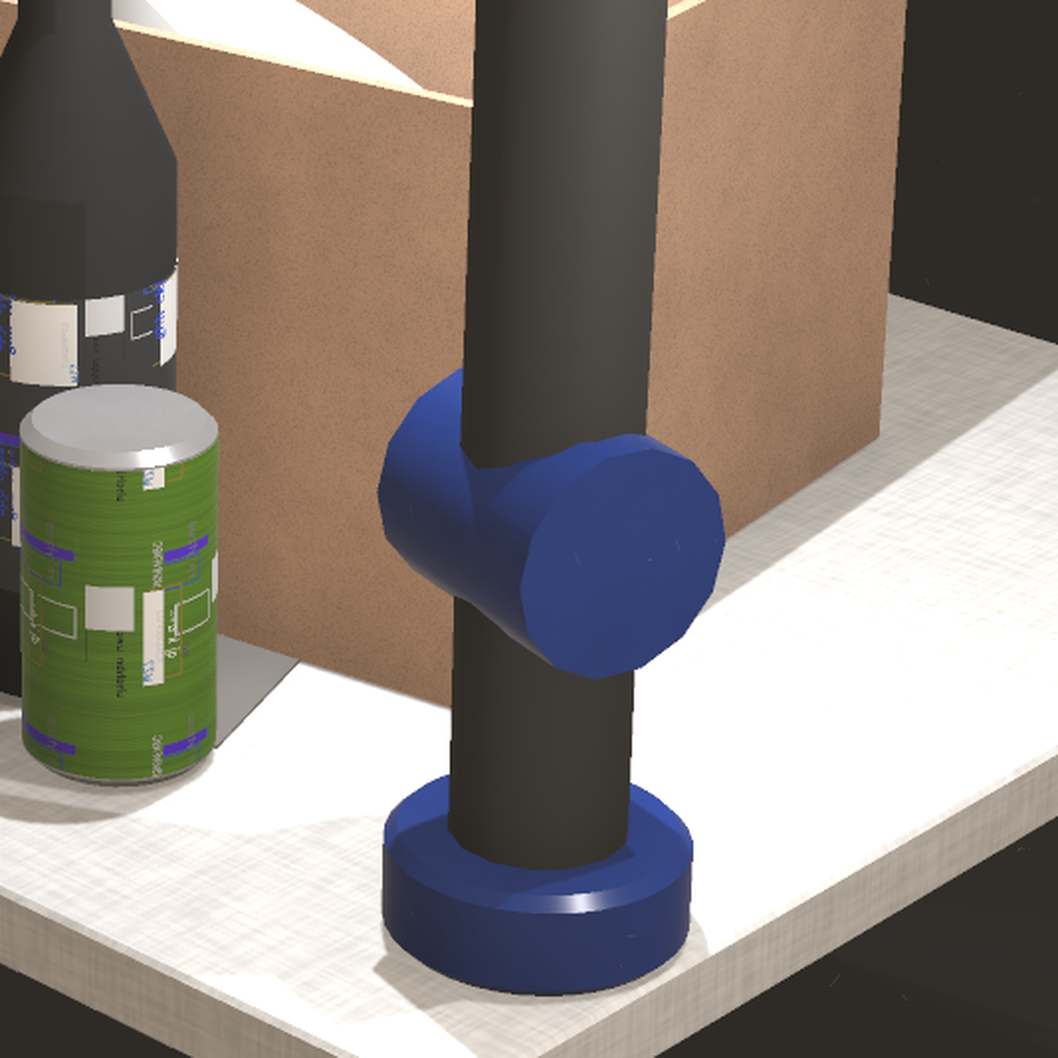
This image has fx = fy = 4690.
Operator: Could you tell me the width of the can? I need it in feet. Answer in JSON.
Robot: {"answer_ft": 0.2}
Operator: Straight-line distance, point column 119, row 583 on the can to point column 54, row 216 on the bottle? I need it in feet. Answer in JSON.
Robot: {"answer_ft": 0.4}
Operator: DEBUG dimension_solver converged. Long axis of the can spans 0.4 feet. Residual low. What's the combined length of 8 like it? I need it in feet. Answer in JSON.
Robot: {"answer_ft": 3.2}
